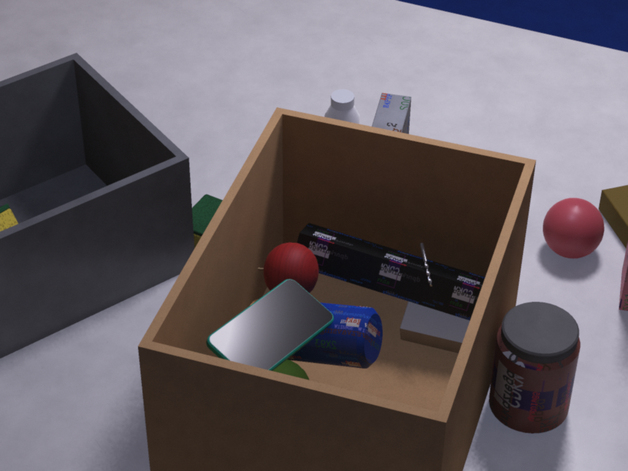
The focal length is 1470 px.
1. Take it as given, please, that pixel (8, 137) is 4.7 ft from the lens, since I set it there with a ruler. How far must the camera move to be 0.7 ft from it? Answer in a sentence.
Going by the figure you gave, it's 4 ft.
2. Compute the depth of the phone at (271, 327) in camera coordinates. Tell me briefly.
Depth: 3.9 ft.
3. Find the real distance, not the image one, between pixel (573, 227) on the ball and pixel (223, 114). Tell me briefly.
Straight line: 1.4 ft.
